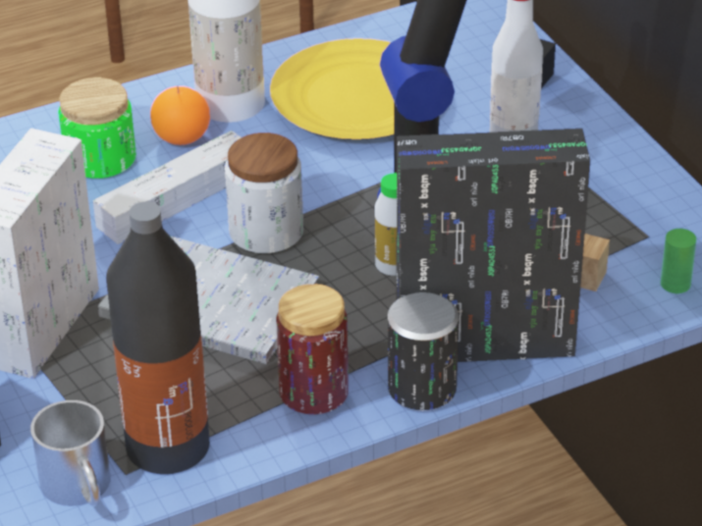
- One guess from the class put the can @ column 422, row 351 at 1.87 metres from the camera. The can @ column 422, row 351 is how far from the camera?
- The depth of the can @ column 422, row 351 is 2.13 metres.
